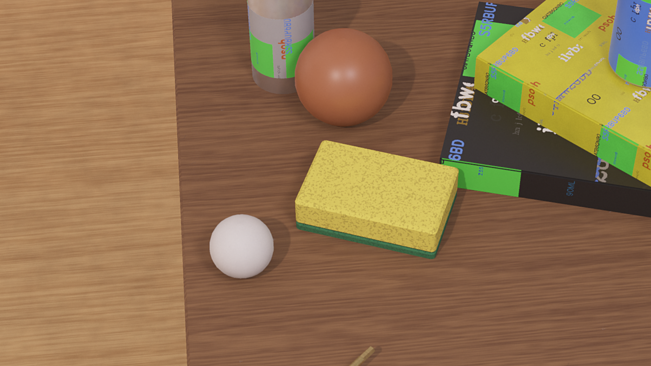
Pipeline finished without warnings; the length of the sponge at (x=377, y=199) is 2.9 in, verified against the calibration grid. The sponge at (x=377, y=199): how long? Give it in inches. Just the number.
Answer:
2.9
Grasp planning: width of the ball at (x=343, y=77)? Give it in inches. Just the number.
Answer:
2
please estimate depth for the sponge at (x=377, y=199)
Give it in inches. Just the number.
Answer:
28.1
